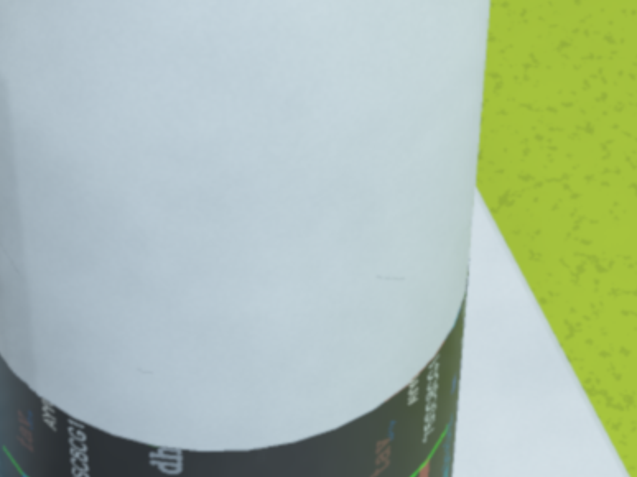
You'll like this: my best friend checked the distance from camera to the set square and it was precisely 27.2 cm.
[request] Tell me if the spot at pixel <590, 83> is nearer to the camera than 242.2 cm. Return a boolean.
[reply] true
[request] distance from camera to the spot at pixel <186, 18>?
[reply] about 43.4 cm
